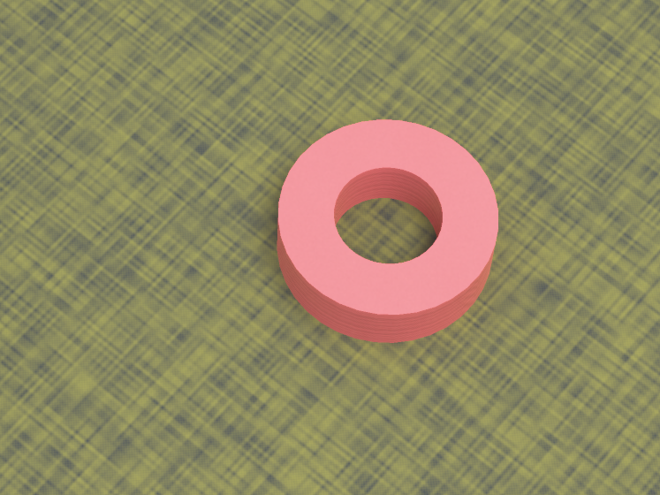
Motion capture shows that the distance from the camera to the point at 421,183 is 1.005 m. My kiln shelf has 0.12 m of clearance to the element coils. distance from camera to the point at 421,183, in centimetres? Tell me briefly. It's 100.5 centimeters away.
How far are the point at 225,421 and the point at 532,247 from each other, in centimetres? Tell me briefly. 14.1 centimeters
